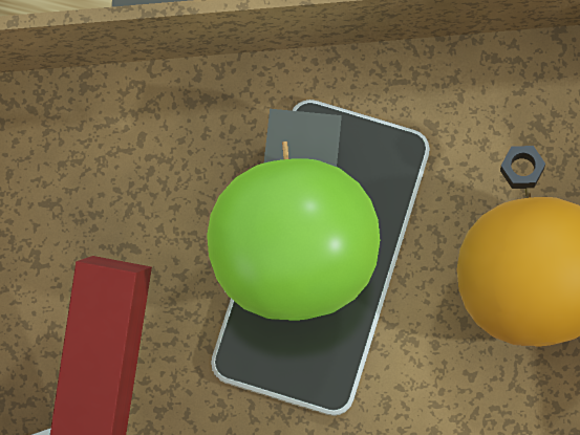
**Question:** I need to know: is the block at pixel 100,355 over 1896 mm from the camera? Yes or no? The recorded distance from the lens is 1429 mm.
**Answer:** No.

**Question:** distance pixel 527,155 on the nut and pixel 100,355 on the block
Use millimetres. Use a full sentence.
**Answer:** The Euclidean distance from pixel 527,155 on the nut to pixel 100,355 on the block measures 328 mm.

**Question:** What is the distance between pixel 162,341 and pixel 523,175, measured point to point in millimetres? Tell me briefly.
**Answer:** Straight-line distance, pixel 162,341 to pixel 523,175: 289 mm.

